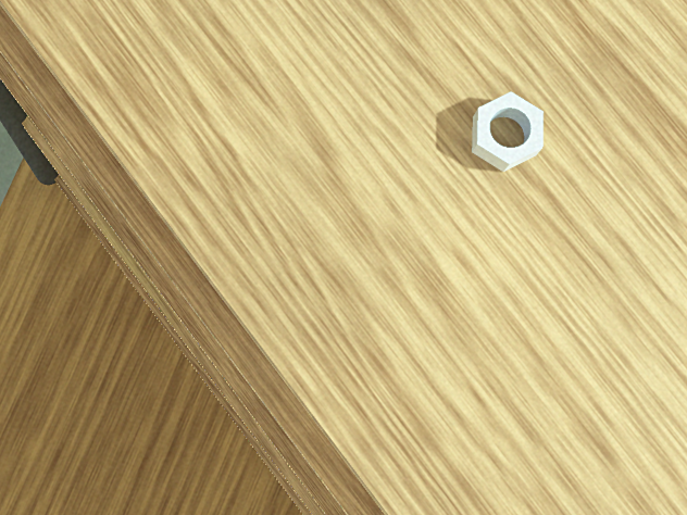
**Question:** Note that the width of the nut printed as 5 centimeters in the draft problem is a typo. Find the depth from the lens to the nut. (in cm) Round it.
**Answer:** 34 centimeters

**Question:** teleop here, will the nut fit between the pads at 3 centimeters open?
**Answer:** yes

